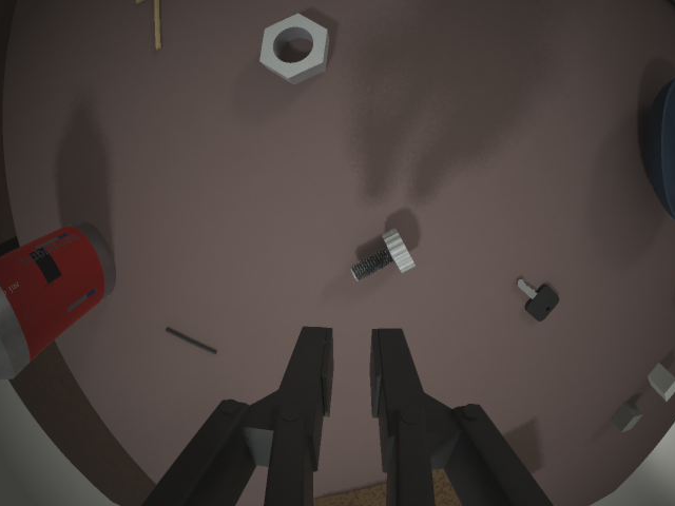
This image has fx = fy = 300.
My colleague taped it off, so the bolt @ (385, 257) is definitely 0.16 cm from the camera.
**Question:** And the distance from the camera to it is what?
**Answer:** That 0.16 cm doesn't fit this picture. I'd estimate 0.16 meters.

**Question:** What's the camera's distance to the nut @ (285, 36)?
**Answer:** 0.127 meters

